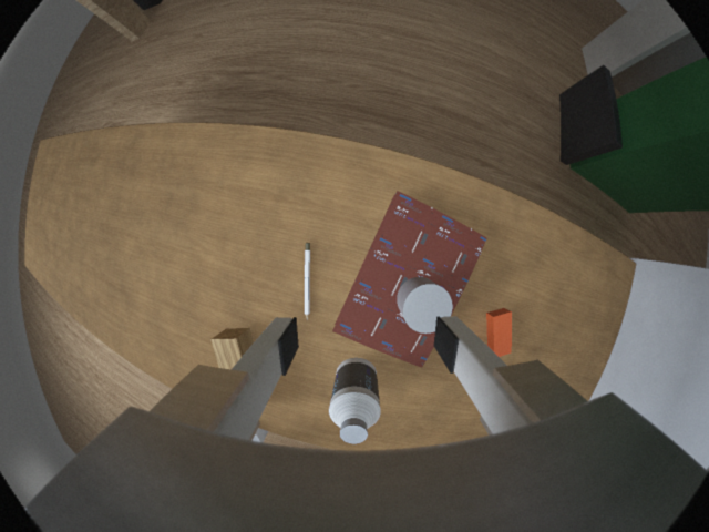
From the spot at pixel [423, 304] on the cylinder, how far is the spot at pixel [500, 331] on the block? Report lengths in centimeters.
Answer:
~16.5cm
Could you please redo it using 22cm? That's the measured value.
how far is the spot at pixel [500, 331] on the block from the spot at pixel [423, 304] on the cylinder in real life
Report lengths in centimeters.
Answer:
It comes to 22cm.
